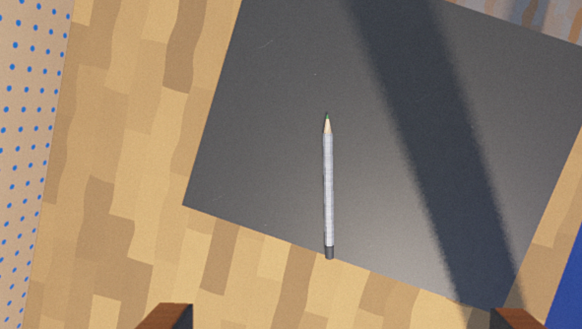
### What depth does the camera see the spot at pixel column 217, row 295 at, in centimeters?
42.2

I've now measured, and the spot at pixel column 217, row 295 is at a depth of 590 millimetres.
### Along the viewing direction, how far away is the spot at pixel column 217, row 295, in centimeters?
59

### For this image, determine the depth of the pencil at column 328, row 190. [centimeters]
53.2

